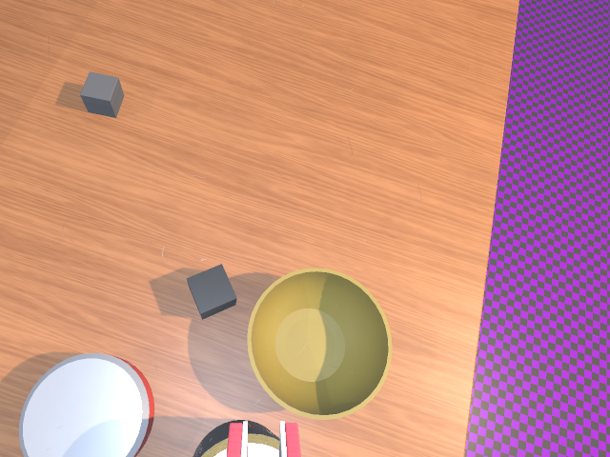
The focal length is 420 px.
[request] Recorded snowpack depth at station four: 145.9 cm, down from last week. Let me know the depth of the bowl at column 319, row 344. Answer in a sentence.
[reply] The bowl at column 319, row 344 has a depth from the camera of 35 cm.
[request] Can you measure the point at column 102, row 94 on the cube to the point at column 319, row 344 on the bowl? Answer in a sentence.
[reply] A string stretched from the point at column 102, row 94 on the cube to the point at column 319, row 344 on the bowl would measure 29.4 cm.
